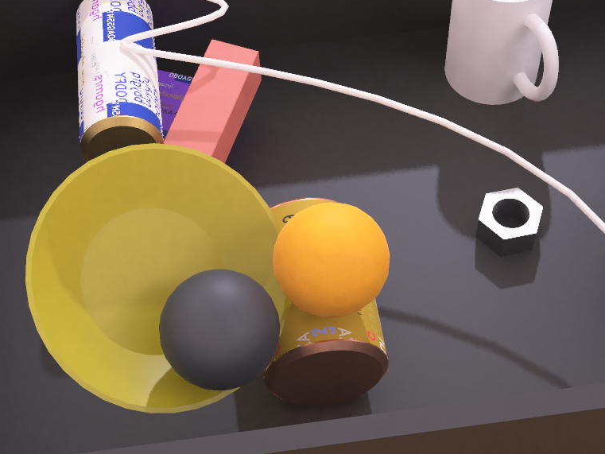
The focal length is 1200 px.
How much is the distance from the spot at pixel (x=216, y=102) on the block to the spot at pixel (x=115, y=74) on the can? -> Straight line: 3 in.
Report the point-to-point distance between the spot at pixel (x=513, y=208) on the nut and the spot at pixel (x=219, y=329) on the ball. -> Roughly 11 in in a straight line.
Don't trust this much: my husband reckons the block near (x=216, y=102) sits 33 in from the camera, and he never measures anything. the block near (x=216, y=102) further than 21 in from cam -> Yep.
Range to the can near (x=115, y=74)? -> 30 in from the camera.
